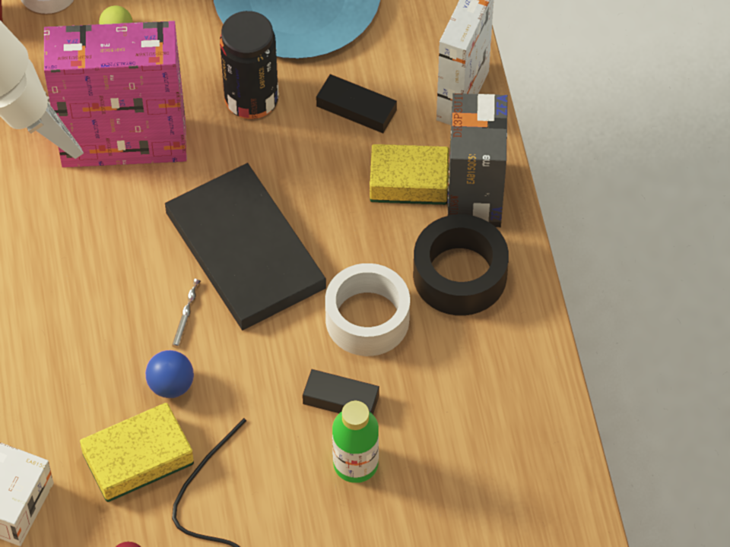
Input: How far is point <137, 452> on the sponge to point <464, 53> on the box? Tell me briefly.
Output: Just about 0.62 metres.
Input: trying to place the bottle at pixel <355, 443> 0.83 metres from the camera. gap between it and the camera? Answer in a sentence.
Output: Its depth is about 2.9 metres.
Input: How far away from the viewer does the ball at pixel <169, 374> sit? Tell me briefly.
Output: 2.99 metres or so.
